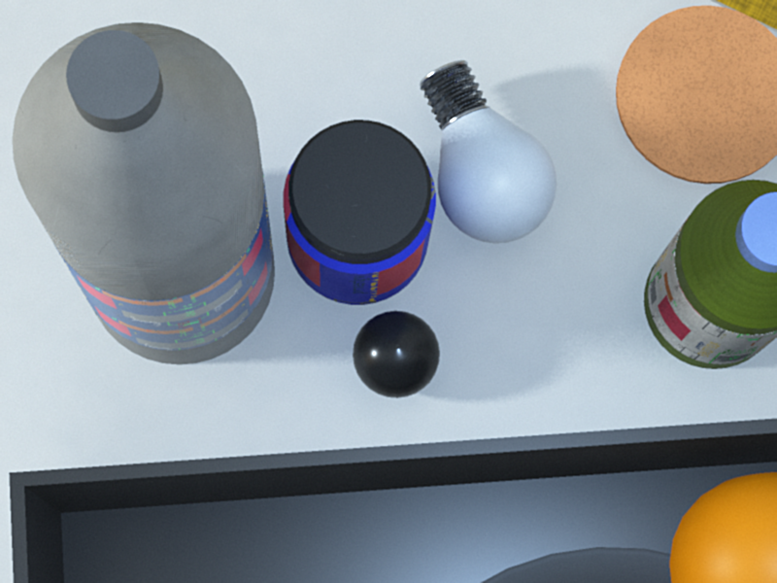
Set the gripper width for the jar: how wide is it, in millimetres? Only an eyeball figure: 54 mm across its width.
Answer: I'd estimate 65 mm.
